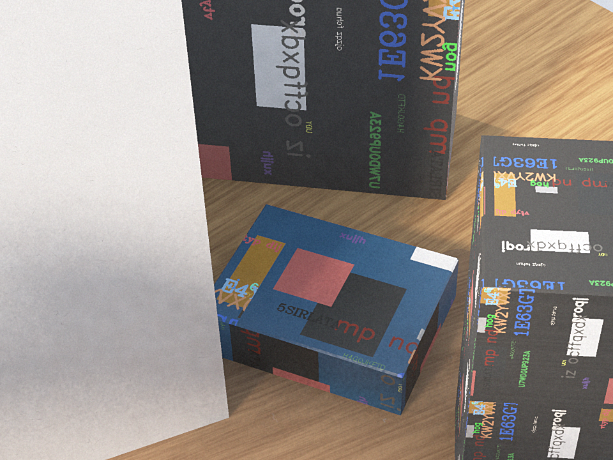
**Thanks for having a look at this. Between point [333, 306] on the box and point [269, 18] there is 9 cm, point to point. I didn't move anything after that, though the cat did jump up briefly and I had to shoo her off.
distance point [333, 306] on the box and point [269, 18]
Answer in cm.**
9

